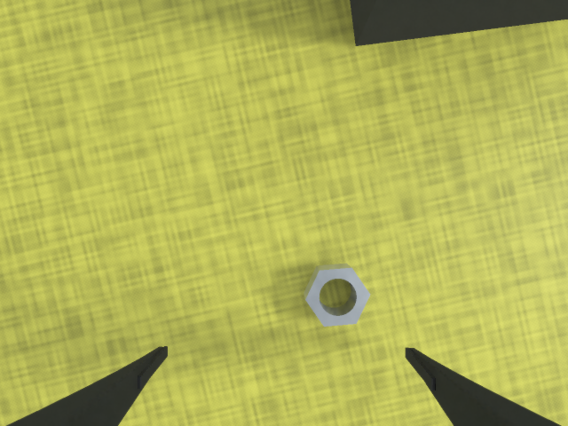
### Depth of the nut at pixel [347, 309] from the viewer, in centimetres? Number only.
17

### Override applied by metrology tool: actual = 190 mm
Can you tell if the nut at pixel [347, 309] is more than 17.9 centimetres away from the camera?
yes

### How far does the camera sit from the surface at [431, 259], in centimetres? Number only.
20

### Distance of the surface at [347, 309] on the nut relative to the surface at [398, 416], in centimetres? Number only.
7

